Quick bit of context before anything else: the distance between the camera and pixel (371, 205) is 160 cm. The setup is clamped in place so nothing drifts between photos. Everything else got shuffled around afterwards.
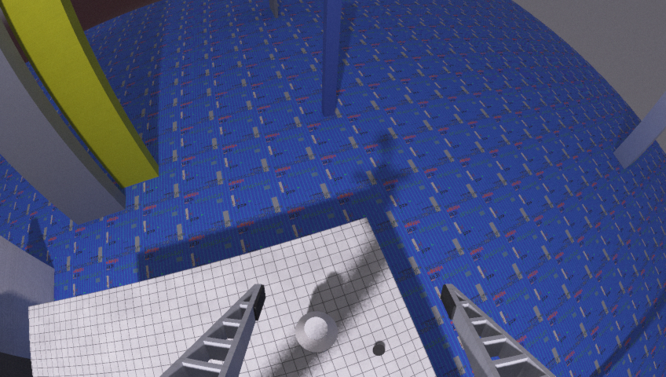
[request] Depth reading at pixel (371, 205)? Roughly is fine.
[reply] 160 cm.
